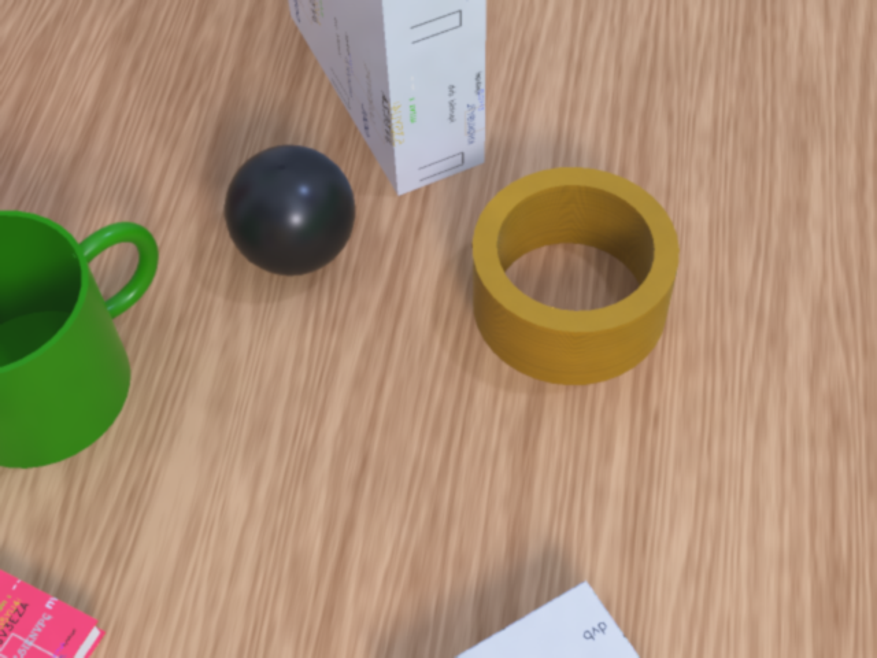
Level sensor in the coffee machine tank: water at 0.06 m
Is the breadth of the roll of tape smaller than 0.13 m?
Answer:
yes
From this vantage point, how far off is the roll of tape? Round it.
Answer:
Looks like 0.66 m.
